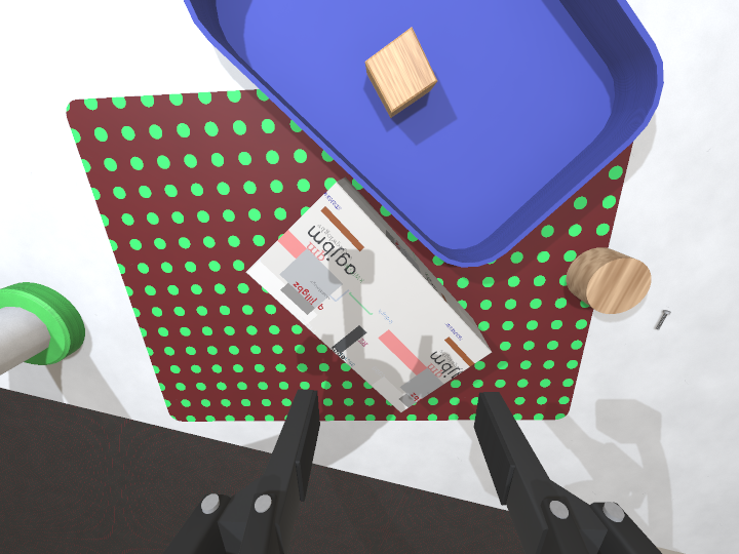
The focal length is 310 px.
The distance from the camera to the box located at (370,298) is 0.25 m.
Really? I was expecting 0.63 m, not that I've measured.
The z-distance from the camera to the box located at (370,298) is 0.25 m.
